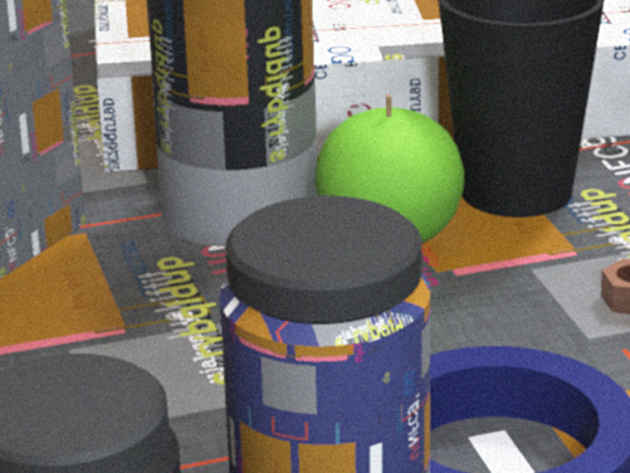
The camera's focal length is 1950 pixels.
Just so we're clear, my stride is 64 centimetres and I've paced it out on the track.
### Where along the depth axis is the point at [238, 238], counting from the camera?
The depth is 61.7 centimetres.

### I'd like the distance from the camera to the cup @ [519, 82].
89.3 centimetres from the camera.

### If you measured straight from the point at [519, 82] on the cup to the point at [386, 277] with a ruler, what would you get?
That's roughly 31.7 centimetres.

